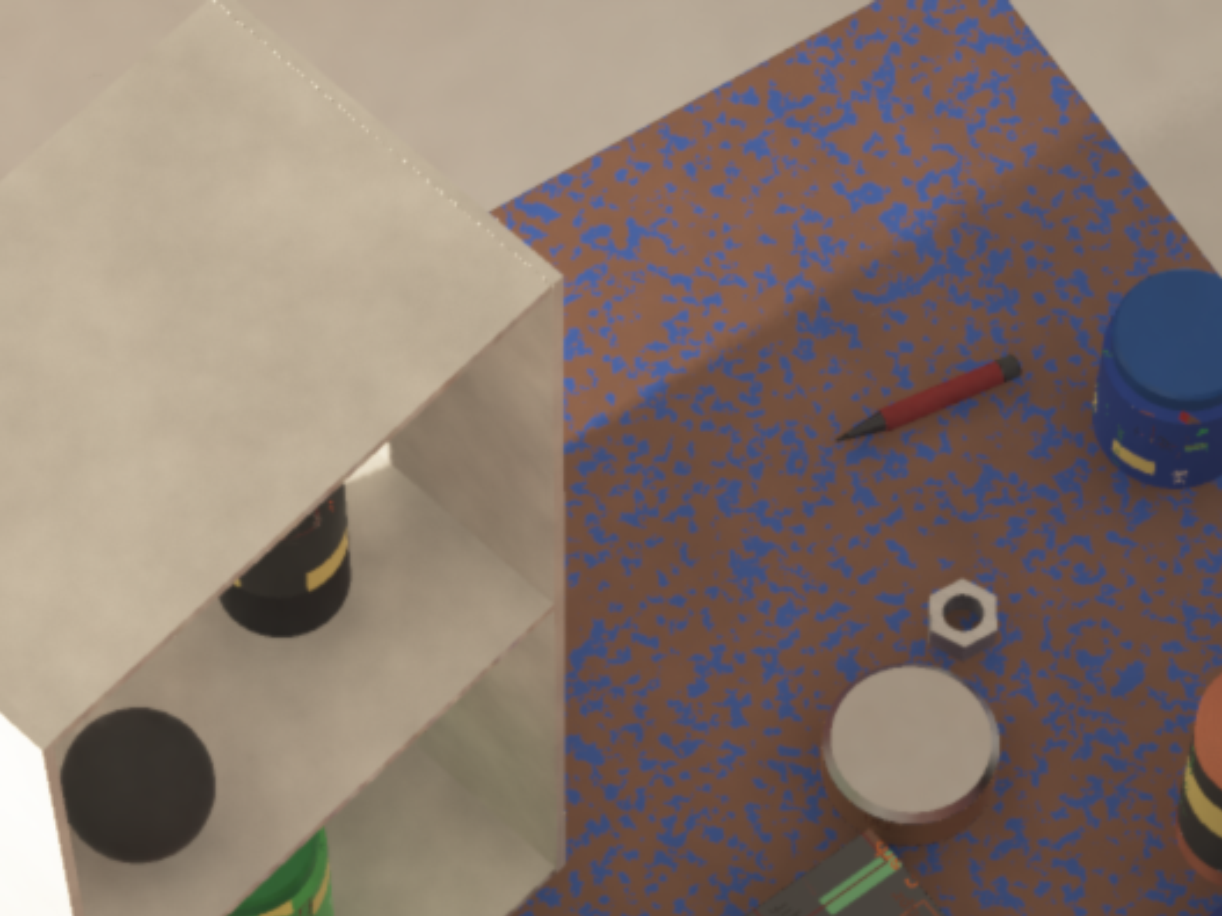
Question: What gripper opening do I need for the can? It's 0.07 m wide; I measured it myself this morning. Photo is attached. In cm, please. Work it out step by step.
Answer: Actual size = 7.0 cm (your figure)
There's nothing to calculate: the width is 7.0 cm.
